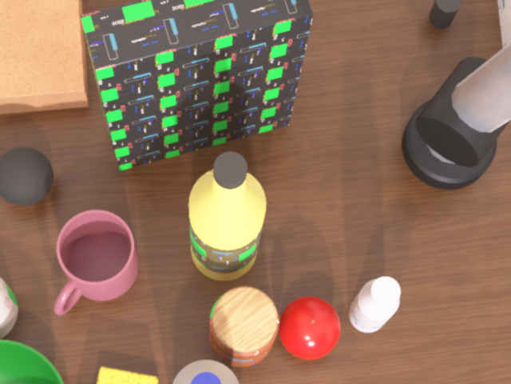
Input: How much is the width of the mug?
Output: 0.087 metres
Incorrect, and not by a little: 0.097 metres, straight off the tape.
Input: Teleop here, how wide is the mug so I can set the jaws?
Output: 0.097 metres
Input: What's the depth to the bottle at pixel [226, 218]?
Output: 1.158 metres
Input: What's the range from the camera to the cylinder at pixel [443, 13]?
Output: 1.457 metres
